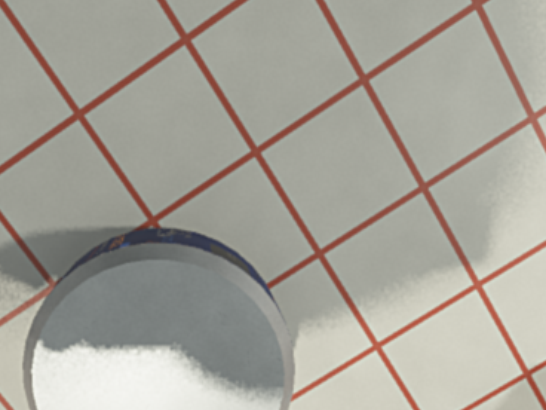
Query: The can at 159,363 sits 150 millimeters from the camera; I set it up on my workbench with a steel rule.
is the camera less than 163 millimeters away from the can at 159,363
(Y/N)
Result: Y.
